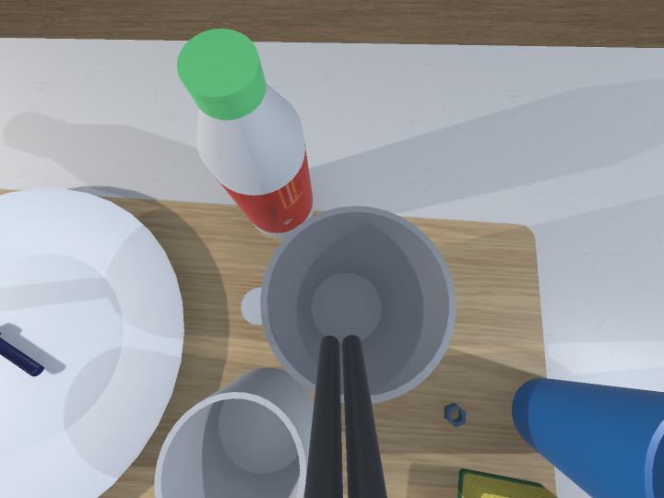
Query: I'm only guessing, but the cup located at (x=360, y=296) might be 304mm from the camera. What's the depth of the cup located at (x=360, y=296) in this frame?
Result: Looks like 236mm.
